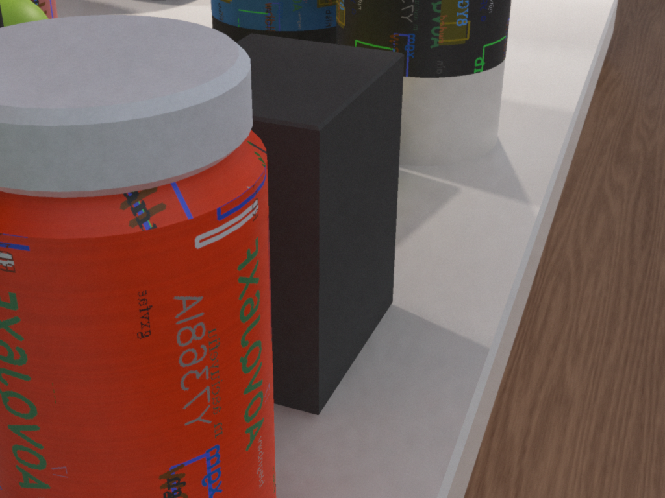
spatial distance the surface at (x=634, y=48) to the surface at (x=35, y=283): 3.38 m
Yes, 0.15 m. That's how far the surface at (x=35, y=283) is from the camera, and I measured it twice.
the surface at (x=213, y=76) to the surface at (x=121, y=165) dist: 0.02 m
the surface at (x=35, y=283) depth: 0.15 m
